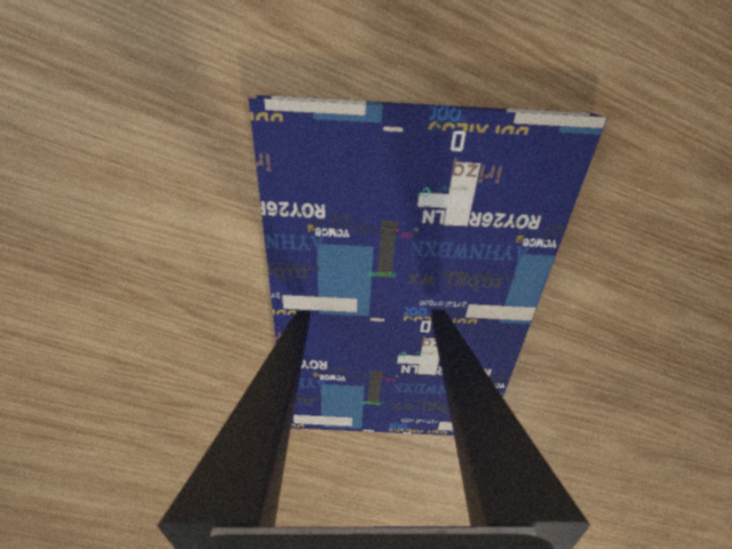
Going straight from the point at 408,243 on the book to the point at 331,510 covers 0.288 m.
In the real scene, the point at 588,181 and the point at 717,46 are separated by 0.062 m, point to point.
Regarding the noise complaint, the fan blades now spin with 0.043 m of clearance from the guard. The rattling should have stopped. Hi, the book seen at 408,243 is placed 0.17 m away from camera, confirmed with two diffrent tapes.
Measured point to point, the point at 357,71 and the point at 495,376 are 0.178 m apart.
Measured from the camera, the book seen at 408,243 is 0.17 m away.
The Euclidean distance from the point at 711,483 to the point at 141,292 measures 0.444 m.
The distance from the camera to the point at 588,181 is 0.165 m.
